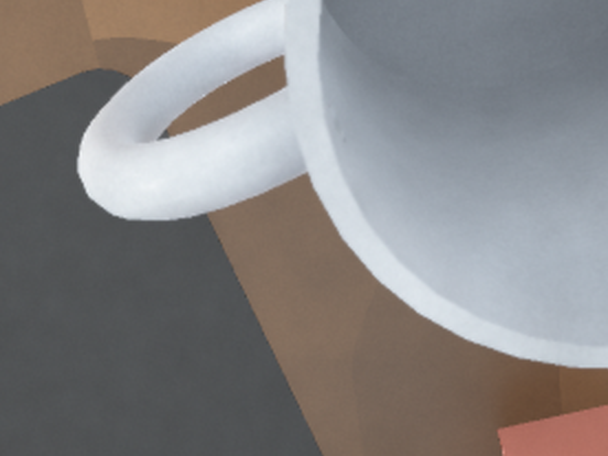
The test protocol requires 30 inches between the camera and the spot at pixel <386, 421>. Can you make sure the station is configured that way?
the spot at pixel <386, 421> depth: 8.6 inches.
